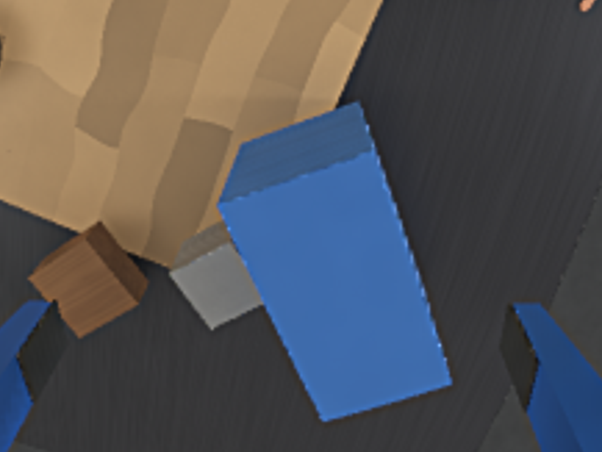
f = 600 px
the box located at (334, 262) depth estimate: 11 inches
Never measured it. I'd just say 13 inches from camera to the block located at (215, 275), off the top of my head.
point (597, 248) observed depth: 47 inches
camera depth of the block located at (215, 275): 14 inches
